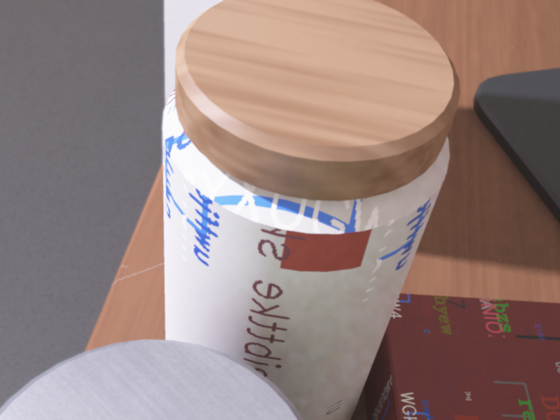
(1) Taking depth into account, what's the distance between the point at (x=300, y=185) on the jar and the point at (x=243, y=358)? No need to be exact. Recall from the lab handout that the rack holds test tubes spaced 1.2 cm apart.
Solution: 6 cm
